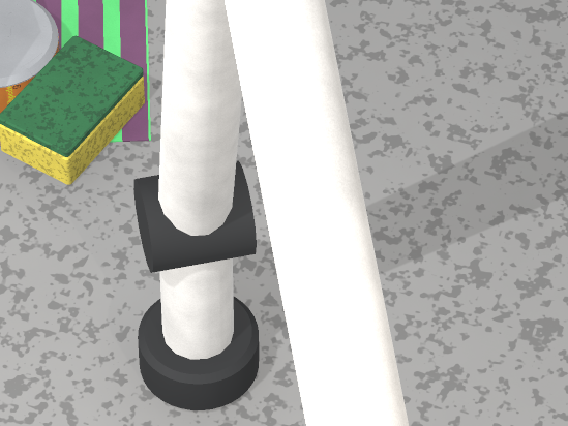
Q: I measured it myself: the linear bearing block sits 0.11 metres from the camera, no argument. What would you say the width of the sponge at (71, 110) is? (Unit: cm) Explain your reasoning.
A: Depth ≈ 191.8 cm
Endpoints: (35, 76), (109, 142)
Apparent span = √((109 − 35)² + (142 − 76)²) = 99 px
Focal length ≈ 2980 px
True span = depth × apparent span / focal length = 191.8 × 99 / 2980 = 6.4 cm
